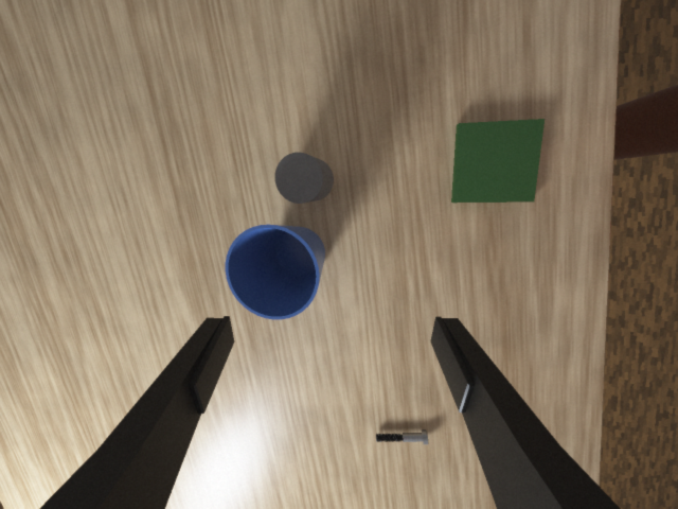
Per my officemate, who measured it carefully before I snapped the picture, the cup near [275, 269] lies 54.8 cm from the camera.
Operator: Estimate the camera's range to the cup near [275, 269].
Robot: 54.8 cm
